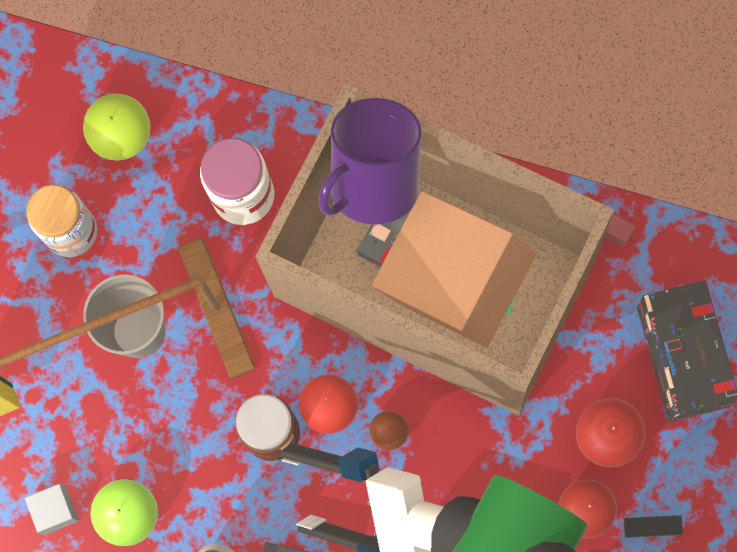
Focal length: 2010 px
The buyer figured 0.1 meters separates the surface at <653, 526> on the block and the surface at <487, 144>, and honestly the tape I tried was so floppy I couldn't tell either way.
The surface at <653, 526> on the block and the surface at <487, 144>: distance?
Approx. 0.93 meters.
